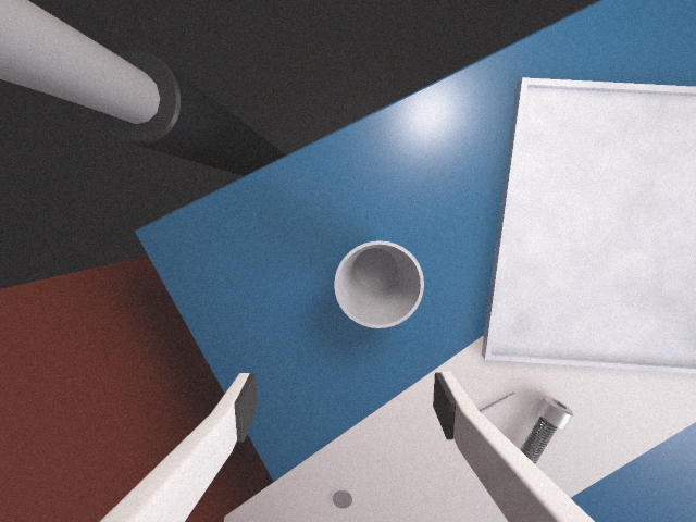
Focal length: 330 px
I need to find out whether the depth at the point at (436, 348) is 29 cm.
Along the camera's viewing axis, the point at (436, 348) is 38 cm out.
